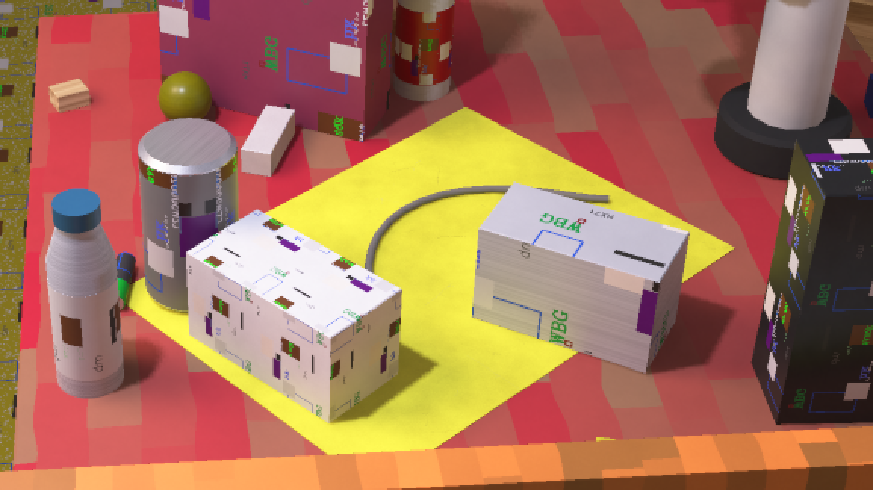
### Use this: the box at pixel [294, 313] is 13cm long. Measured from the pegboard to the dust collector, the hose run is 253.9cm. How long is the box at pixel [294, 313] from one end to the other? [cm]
13

